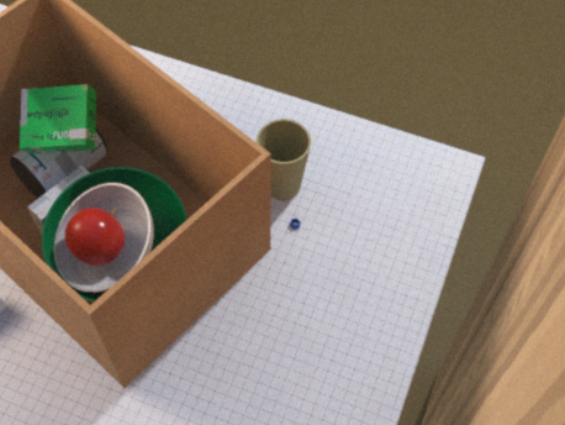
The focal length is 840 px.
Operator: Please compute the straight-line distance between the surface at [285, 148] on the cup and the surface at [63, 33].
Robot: 32.7 cm.
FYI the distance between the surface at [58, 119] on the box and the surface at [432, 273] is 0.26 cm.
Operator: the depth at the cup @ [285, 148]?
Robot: 112.4 cm.
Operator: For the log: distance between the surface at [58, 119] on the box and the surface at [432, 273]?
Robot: About 51.6 cm, going by the photo. Is 0.26 cm a typo?
